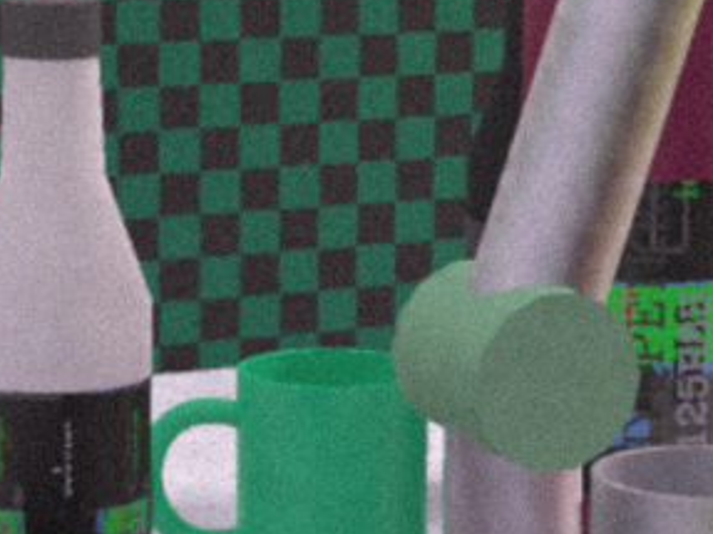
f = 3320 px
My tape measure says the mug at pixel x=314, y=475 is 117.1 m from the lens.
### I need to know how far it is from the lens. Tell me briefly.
About 117.1 centimetres, going by the photo. Is 117.1 m a typo?

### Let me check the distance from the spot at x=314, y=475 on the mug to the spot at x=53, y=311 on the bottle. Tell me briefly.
About 19.2 centimetres, straight-line.

